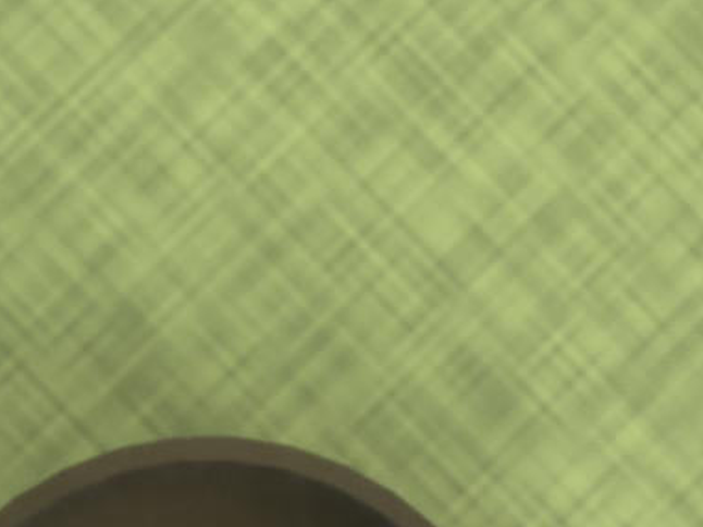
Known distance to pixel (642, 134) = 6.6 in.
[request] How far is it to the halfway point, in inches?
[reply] That would be 3.3 in.
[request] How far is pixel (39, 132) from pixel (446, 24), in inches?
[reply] A string stretched from pixel (39, 132) to pixel (446, 24) would measure 2.7 in.
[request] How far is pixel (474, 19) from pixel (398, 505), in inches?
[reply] A string stretched from pixel (474, 19) to pixel (398, 505) would measure 3.3 in.
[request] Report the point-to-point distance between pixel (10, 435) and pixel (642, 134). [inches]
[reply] Going straight from pixel (10, 435) to pixel (642, 134) covers 4.6 in.
